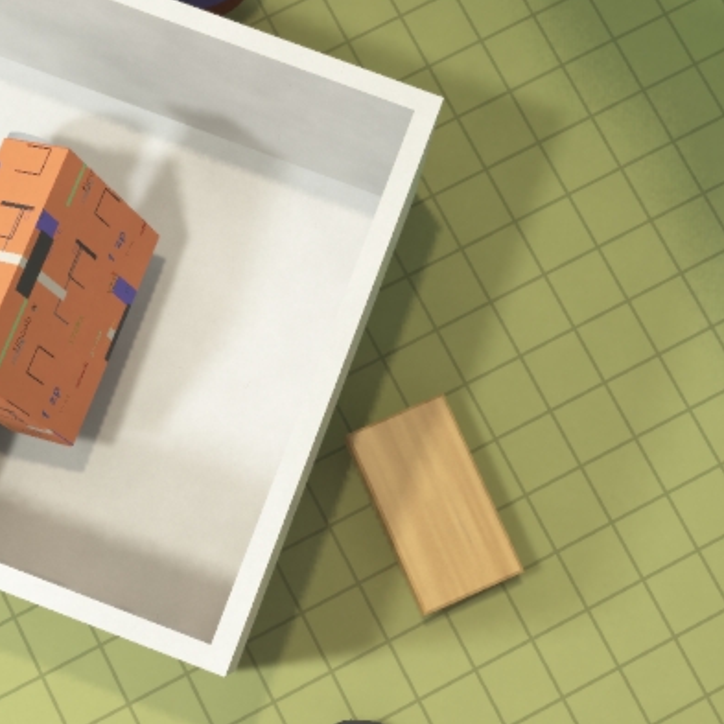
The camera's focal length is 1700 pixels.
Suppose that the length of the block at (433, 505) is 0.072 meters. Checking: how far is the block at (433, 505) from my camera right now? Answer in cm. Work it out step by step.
Physical span = 7.2 cm (as stated)
Opposite edges: (393, 415), (473, 594)
Apparent span = √((473 − 393)² + (594 − 415)²) = 196 px
Distance from the camera = focal length × physical span / apparent span = 1700 × 7.2 / 196 = 62.4 cm
